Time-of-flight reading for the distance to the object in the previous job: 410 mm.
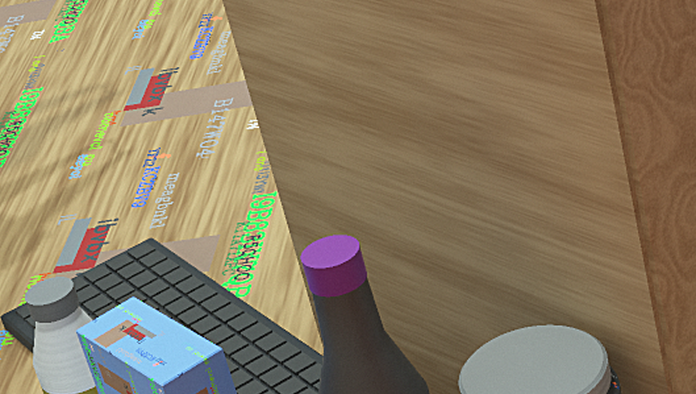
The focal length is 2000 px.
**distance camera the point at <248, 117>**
1678 mm.

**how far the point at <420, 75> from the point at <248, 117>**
620 mm.

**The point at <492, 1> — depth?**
990 mm.

